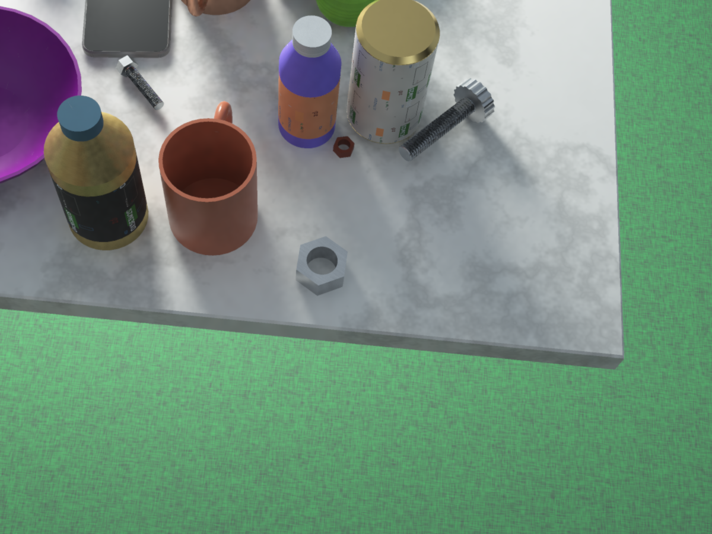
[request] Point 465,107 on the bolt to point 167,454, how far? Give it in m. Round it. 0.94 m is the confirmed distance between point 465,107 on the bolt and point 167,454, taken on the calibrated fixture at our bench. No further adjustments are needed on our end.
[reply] 0.94 m
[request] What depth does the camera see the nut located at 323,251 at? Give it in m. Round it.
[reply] 0.86 m
